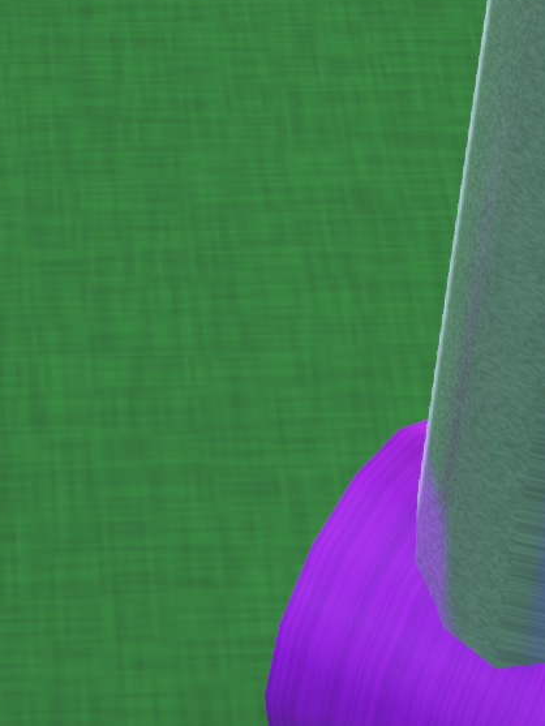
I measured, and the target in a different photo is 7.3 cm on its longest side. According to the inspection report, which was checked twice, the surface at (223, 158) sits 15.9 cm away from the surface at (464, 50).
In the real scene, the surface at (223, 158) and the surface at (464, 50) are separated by 15.9 cm, point to point.
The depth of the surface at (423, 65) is 172.2 cm.
